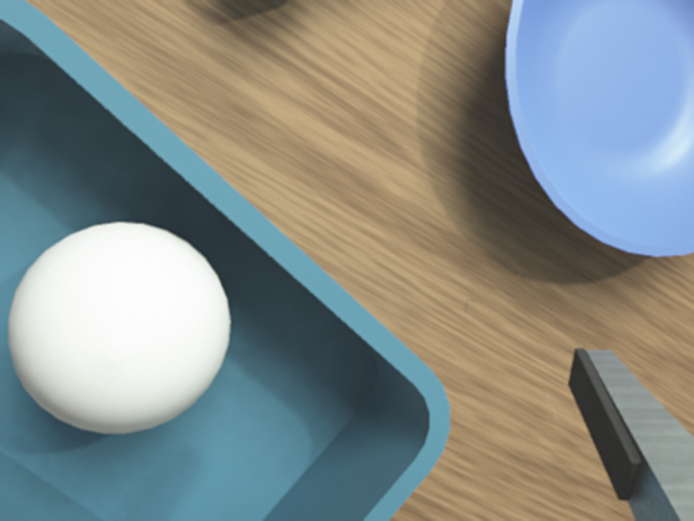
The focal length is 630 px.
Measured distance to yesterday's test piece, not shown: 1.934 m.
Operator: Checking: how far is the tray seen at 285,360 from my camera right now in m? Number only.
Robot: 0.204
